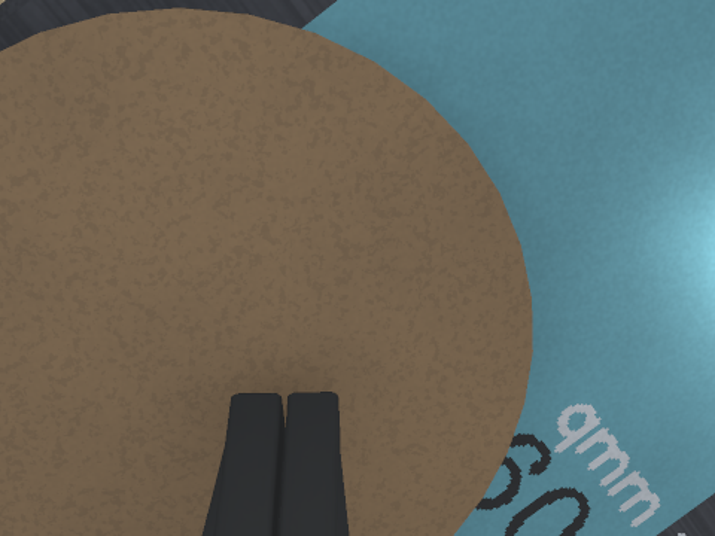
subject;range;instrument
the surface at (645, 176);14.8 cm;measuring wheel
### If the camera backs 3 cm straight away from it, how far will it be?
17.8 cm

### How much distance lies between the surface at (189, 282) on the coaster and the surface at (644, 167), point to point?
8.1 cm

